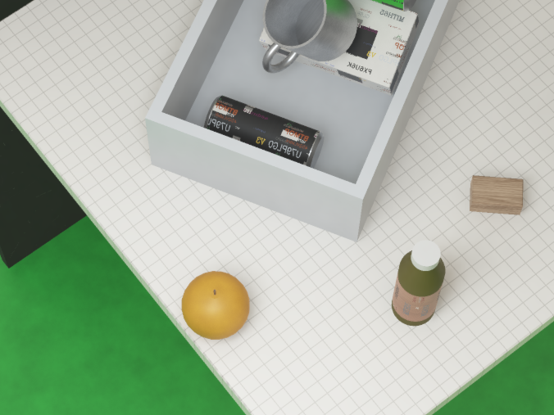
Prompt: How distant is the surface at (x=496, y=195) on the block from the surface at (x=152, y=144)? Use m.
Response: 0.4 m

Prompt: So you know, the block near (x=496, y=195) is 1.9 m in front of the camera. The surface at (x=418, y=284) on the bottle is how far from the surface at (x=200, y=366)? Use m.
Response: 1.1 m

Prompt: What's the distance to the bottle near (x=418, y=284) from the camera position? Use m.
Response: 1.8 m

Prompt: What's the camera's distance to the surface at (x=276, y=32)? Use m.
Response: 1.9 m

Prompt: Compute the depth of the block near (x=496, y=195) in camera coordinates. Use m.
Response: 1.9 m

